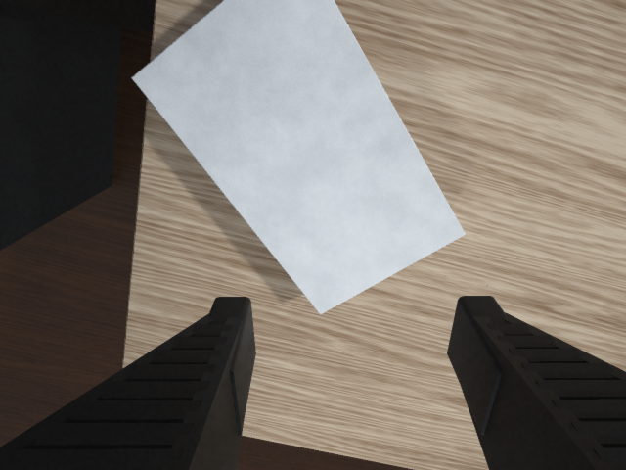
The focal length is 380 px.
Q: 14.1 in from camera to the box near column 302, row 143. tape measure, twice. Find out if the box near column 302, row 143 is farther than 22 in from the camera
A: Nope.
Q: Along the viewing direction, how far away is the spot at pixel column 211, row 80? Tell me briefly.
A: 13.3 in from the camera.
